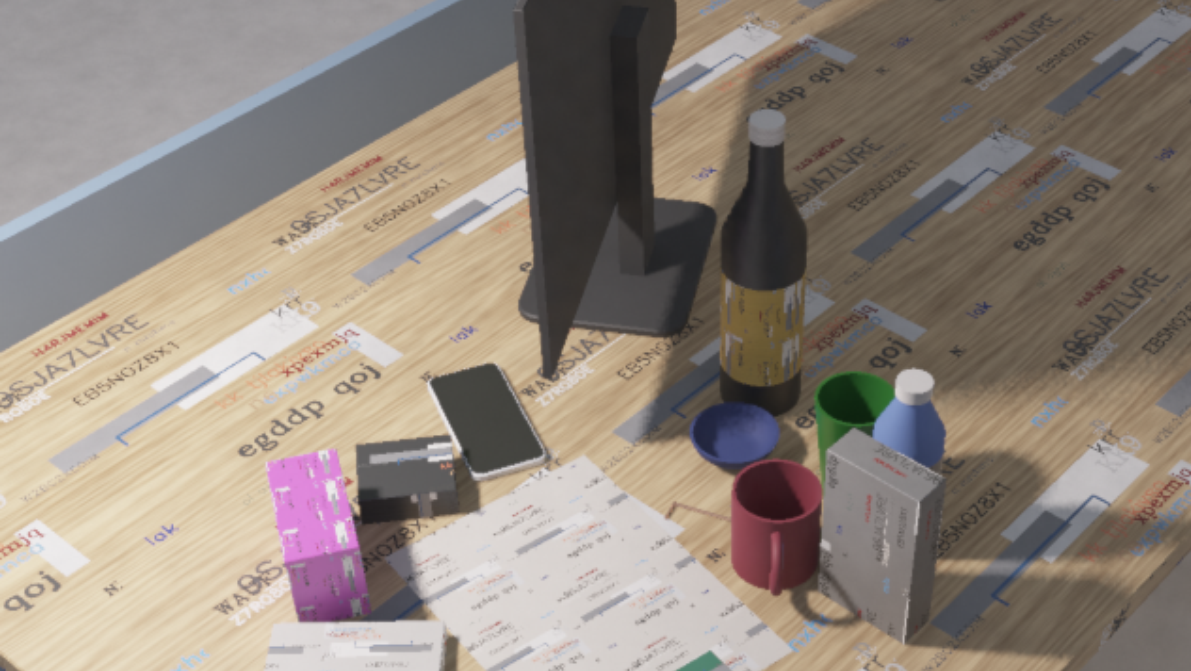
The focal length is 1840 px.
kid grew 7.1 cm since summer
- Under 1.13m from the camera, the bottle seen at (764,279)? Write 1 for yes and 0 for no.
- 0
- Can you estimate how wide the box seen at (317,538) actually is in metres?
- ~0.06m
